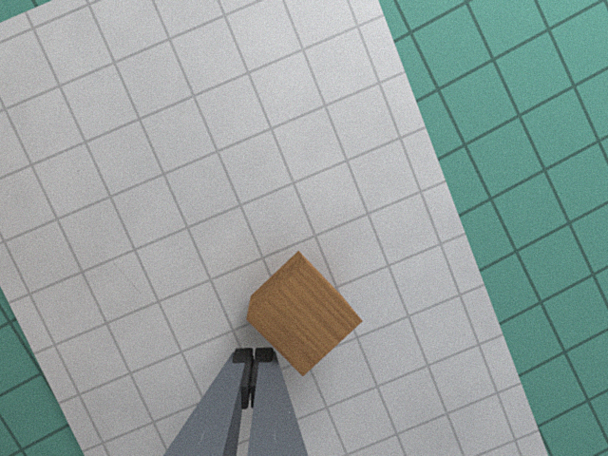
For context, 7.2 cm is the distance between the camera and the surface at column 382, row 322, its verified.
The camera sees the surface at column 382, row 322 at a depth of 7.2 cm.
